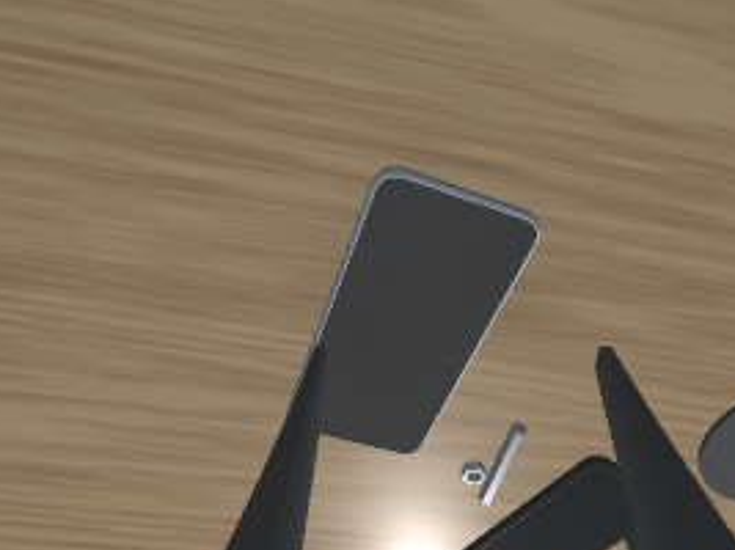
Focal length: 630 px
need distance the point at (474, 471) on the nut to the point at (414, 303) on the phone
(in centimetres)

12.6

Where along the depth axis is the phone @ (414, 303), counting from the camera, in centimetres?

28.9

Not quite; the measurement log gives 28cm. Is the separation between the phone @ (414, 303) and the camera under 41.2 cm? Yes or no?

yes

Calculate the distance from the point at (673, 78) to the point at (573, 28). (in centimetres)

4.4

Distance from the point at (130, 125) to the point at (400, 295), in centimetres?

12.7

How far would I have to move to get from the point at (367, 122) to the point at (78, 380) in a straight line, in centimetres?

19.8

